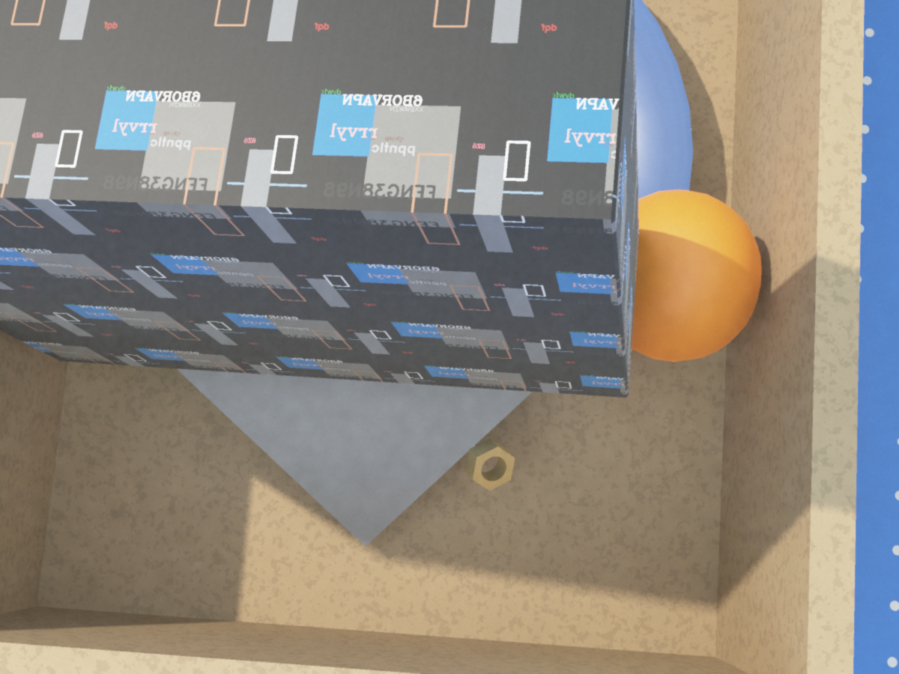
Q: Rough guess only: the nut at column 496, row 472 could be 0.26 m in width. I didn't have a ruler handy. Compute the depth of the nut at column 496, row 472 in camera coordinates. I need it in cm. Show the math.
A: Actual size ≈ 2.0 cm
Endpoints: (469, 450), (510, 478)
Size in pixels = √((510 - 469)² + (478 - 450)²) = 50 px
Focal length ≈ 1150 px
Depth = focal length · actual size / size in pixels = 1150 · 2.0 / 50 = 46.0 cm
